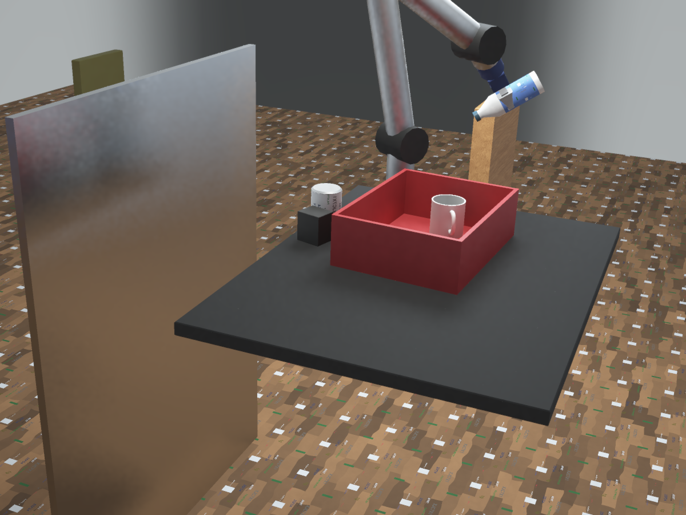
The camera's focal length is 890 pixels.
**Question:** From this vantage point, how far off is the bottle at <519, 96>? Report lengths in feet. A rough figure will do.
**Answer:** The camera is 8 ft from the bottle at <519, 96>.

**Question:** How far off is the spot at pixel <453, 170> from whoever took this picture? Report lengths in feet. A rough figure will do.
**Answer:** Roughly 19 ft.

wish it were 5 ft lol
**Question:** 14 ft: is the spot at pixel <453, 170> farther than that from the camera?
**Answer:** Yes

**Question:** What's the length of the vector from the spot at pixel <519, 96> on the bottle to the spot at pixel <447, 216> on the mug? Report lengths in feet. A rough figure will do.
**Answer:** They're about 2 ft apart.

